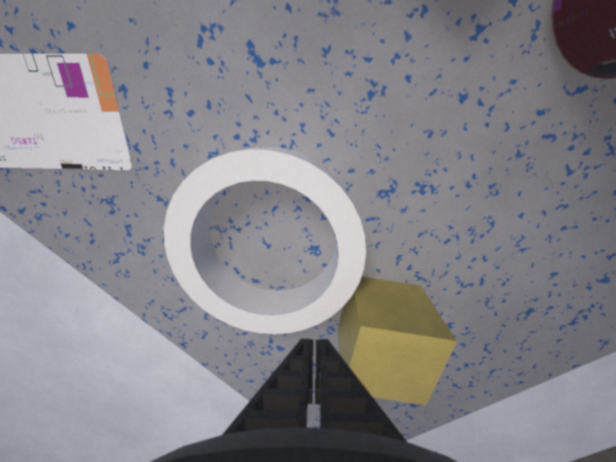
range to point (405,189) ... 13.4 centimetres
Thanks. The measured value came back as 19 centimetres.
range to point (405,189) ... 19 centimetres
